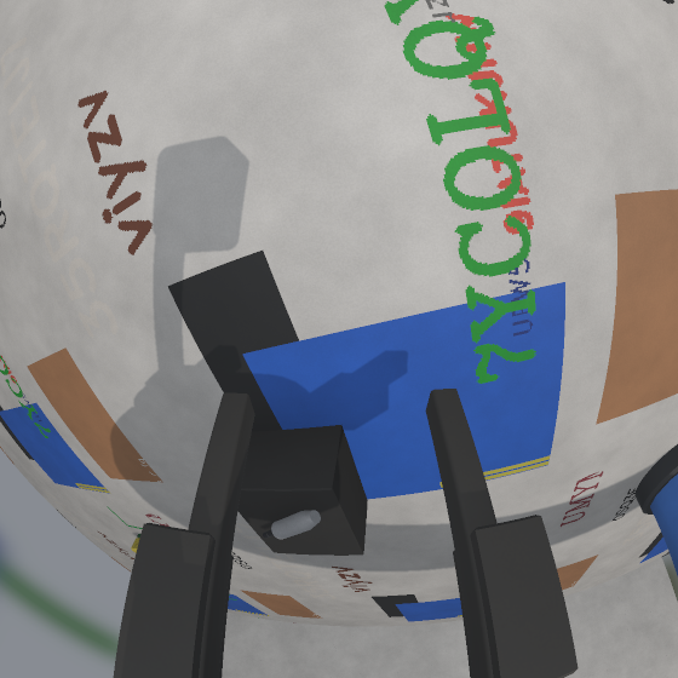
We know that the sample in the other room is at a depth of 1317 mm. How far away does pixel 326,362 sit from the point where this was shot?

153 mm

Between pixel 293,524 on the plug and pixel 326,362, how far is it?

80 mm

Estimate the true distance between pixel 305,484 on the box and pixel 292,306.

79 mm

